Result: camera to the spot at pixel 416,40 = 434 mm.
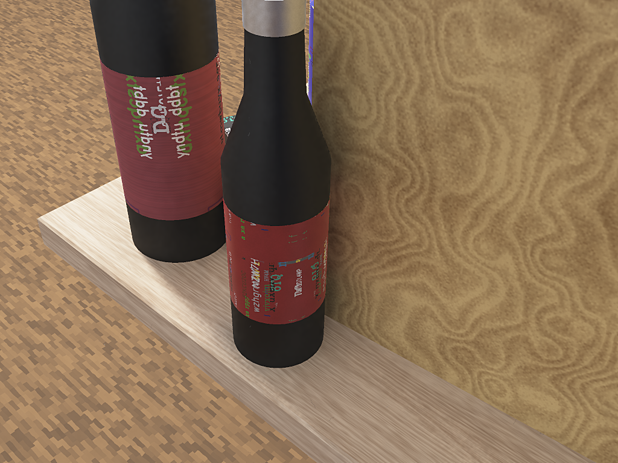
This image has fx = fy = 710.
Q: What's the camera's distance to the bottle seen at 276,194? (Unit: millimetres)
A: roughly 474 millimetres
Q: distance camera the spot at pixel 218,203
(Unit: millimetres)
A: roughly 671 millimetres
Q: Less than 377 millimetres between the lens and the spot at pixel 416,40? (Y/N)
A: N
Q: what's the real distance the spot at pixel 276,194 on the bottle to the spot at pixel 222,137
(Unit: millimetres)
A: roughly 189 millimetres
